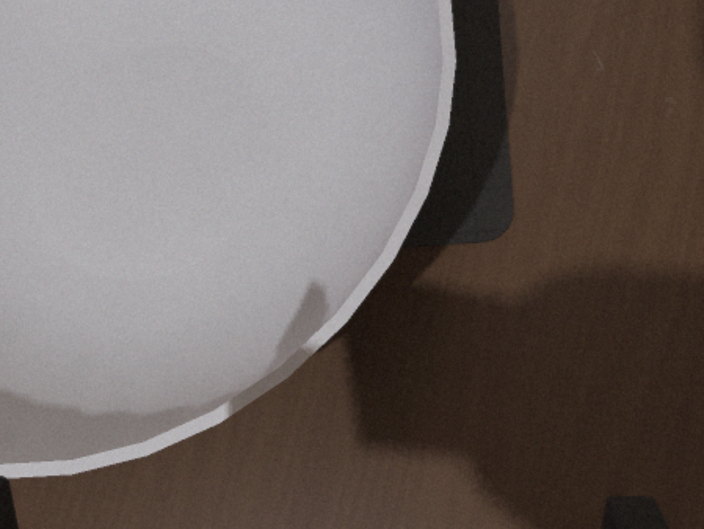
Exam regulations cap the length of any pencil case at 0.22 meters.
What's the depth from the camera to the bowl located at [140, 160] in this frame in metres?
The bowl located at [140, 160] sits about 0.237 meters away.
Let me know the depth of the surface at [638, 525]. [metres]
It's roughly 0.094 meters from the lens.
